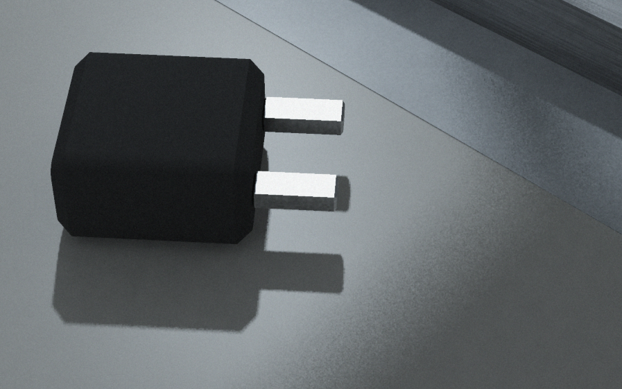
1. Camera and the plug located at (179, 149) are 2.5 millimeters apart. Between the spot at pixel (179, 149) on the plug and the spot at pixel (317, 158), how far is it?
40 millimeters.
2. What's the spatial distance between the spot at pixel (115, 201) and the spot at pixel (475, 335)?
75 millimeters.
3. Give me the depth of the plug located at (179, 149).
That 2.5 millimeters doesn't fit this picture. I'd estimate 353 millimeters.
